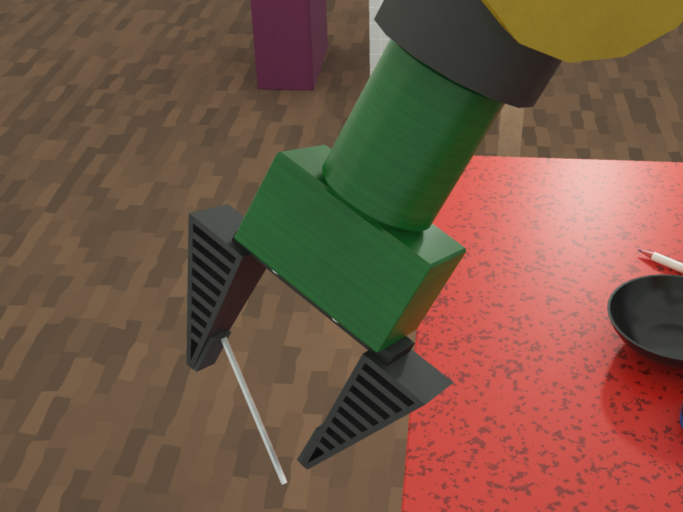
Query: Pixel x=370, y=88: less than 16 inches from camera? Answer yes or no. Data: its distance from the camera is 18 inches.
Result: no
